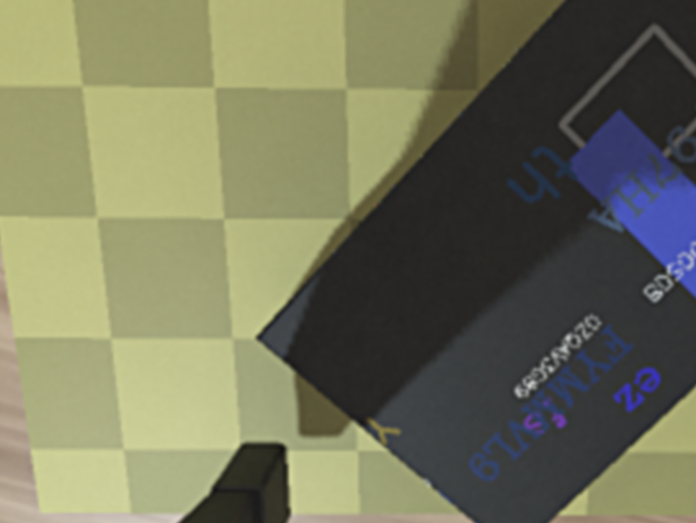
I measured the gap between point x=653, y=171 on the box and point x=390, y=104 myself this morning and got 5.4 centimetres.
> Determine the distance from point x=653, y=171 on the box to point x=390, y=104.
5.4 centimetres
